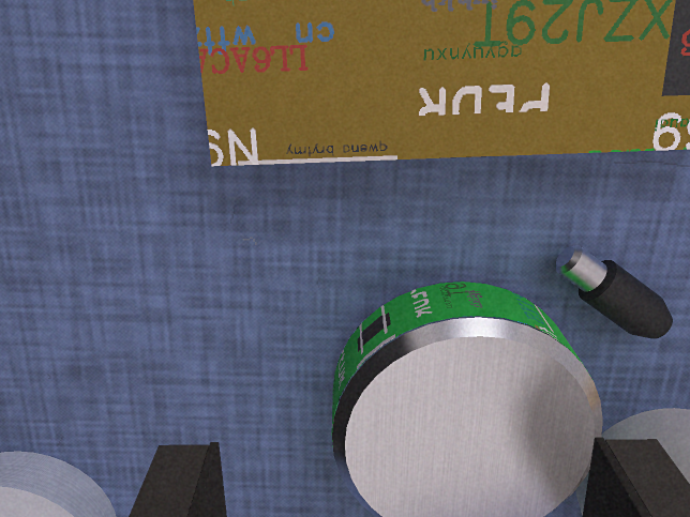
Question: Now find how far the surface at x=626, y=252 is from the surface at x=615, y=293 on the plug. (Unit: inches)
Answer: approximately 0.8 inches

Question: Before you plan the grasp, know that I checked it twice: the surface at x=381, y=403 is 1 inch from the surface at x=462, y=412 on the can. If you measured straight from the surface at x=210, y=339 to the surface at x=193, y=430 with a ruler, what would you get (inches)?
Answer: approximately 1.6 inches

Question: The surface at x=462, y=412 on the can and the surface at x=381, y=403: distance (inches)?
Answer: 1 inch

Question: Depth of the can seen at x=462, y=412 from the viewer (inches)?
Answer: approximately 7.8 inches

